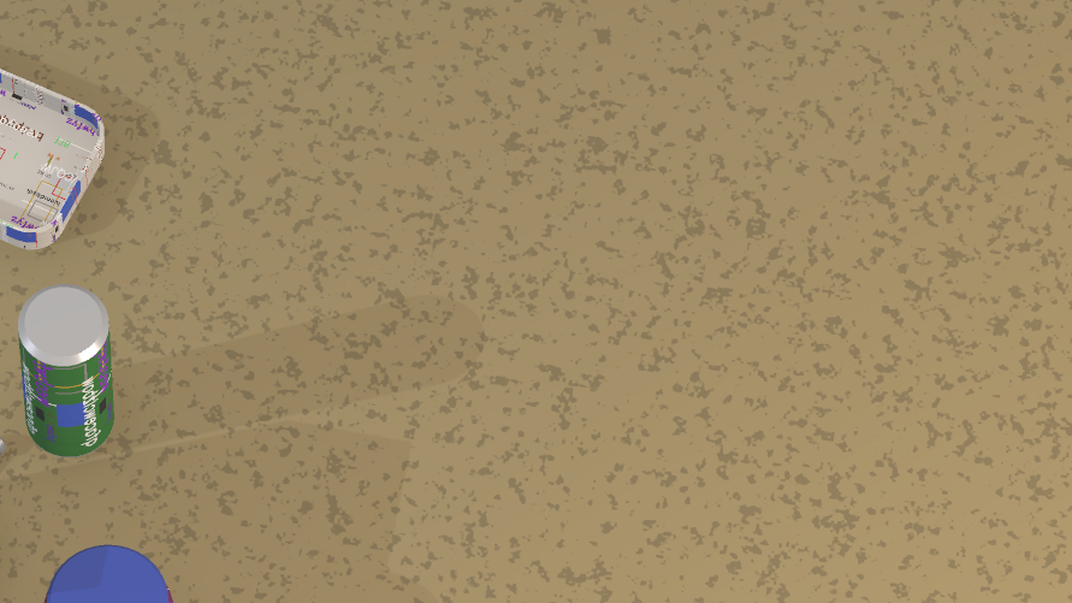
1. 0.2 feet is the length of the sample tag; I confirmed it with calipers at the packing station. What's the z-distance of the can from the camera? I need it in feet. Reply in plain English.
I'd say 10.6 feet.
